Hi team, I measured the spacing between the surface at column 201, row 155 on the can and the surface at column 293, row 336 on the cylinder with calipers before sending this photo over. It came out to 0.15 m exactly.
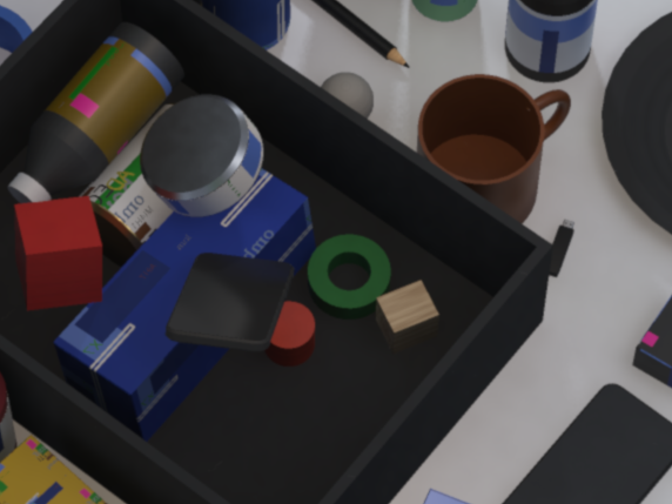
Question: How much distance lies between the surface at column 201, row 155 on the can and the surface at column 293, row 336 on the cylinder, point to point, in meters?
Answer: 0.15 m.

